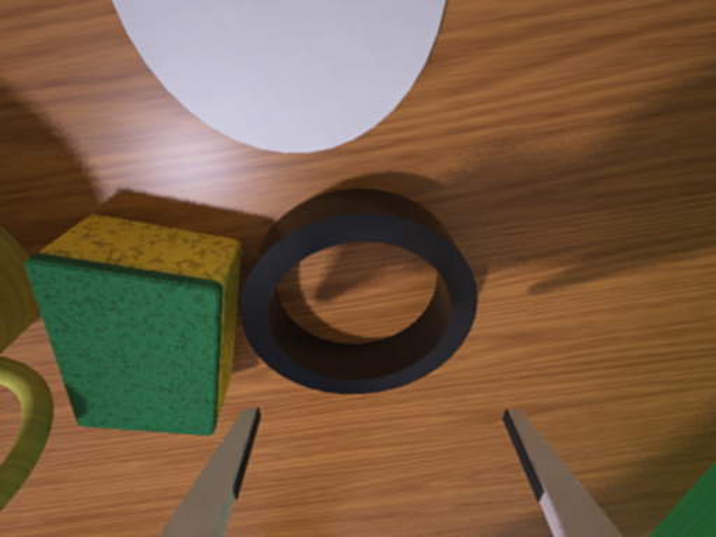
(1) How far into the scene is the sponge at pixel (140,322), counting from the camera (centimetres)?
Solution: 12 centimeters
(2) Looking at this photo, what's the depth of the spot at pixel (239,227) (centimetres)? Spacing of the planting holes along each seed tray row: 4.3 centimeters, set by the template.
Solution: 14.1 centimeters
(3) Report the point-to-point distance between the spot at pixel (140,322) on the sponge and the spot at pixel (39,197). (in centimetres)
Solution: 6.5 centimeters
